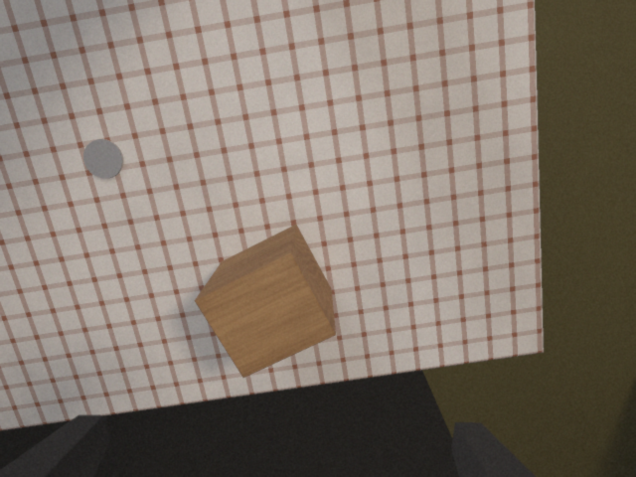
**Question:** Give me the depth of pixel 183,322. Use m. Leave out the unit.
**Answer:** 0.275

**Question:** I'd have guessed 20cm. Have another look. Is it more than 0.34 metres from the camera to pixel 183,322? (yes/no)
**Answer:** No.

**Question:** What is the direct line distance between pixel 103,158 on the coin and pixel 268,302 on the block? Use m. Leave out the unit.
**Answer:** 0.134

